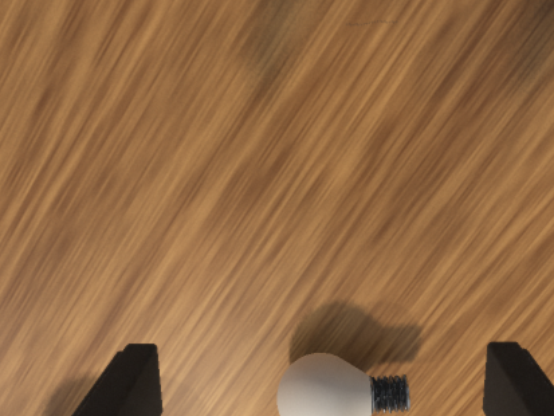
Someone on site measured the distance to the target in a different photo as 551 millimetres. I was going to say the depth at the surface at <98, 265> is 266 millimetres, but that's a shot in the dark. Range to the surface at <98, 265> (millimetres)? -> approx. 212 millimetres
